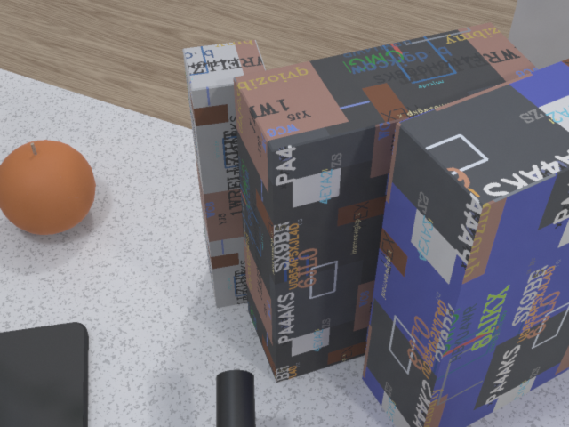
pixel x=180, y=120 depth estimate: 172.4 cm
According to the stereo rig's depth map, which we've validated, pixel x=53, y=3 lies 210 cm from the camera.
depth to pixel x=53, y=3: 210 cm
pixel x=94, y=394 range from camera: 50.1 cm
